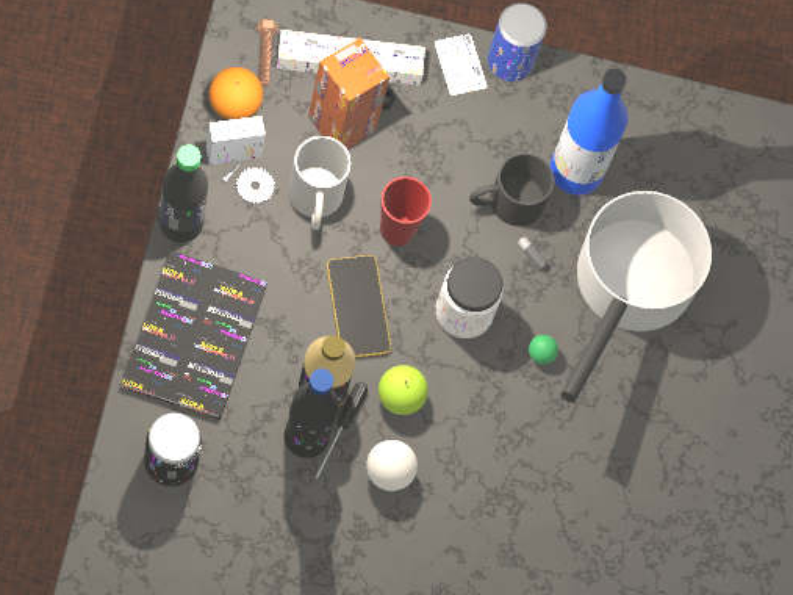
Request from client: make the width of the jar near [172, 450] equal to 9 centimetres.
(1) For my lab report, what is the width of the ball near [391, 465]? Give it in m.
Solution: 0.07
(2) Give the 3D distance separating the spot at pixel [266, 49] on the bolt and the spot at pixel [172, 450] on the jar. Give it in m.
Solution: 0.63
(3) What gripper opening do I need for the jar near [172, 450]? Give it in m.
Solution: 0.07
